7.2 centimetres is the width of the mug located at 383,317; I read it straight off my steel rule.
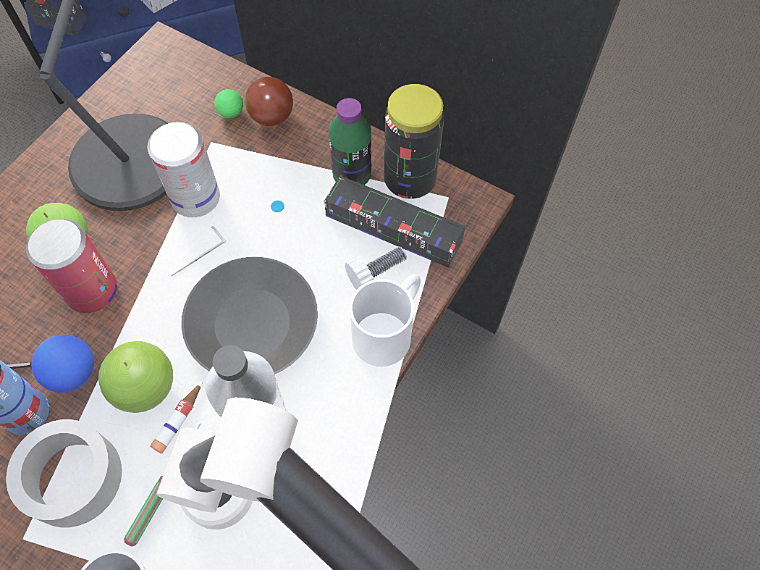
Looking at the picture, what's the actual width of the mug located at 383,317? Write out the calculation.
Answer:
Physical span = 7.2 cm (given)
So the width is 7.2 cm.
